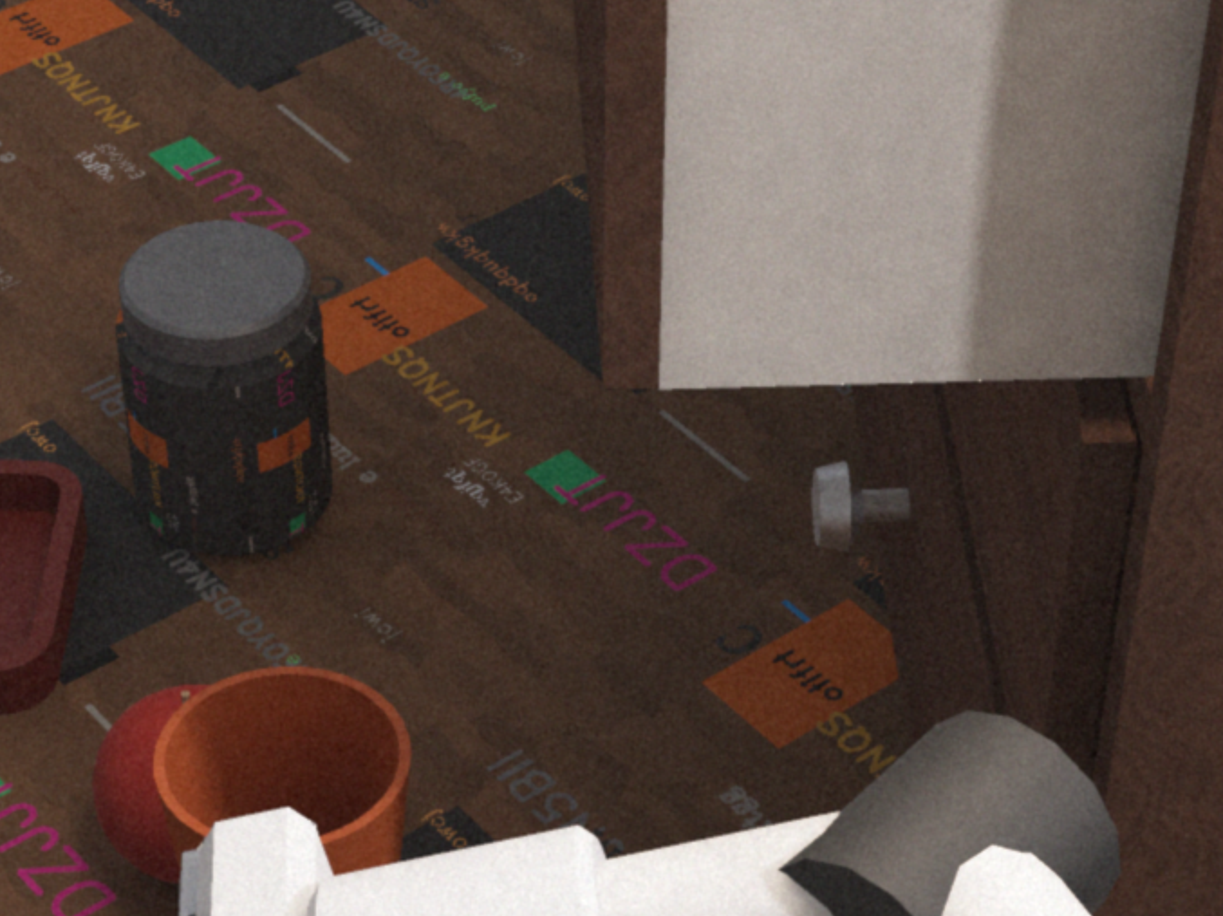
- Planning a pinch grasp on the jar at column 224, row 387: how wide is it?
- Roughly 6.5 centimeters.
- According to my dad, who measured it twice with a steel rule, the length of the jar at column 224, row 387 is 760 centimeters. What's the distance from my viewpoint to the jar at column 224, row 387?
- Roughly 106.5 centimeters.
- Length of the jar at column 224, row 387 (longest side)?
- I think there's been a mix-up: it looks like 10.9 centimeters, not 760 centimeters.
